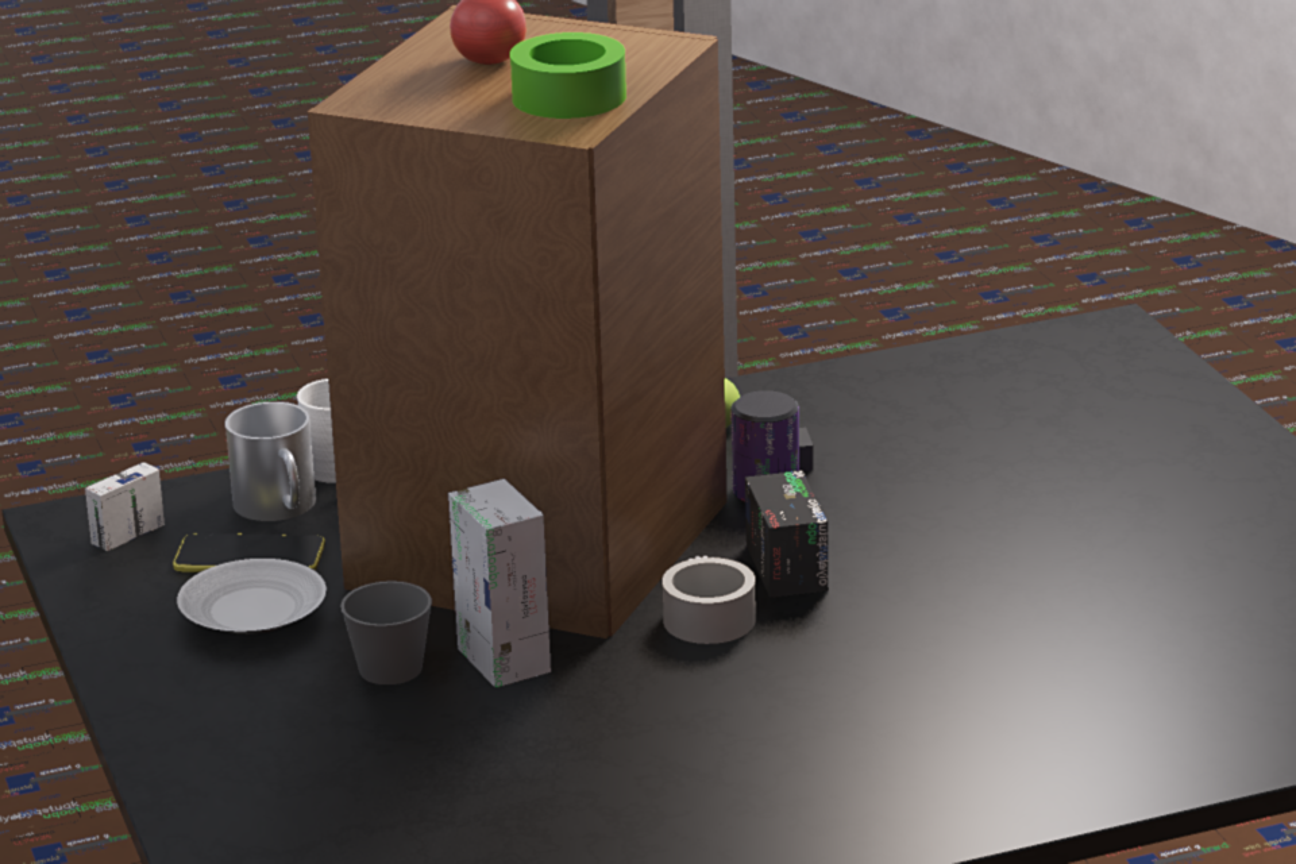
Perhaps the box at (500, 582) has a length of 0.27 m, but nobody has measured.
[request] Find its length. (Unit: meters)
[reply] about 0.2 m
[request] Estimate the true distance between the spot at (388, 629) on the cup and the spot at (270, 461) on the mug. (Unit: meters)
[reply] about 0.4 m
